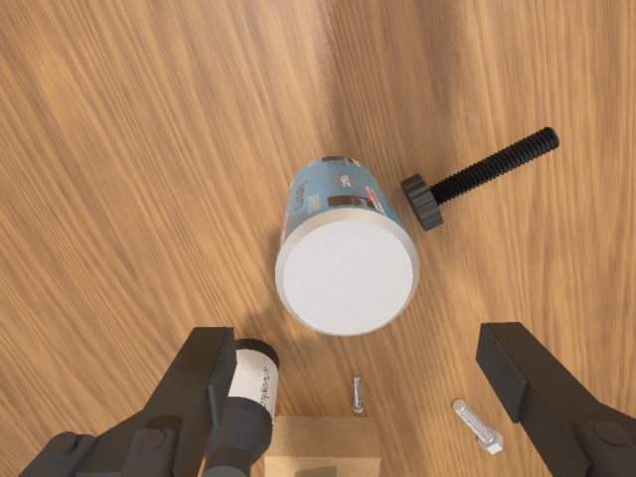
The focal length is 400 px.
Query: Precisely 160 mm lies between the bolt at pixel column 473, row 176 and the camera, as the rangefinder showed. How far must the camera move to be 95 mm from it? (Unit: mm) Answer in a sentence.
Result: Going by the figure you gave, it's 65 mm.
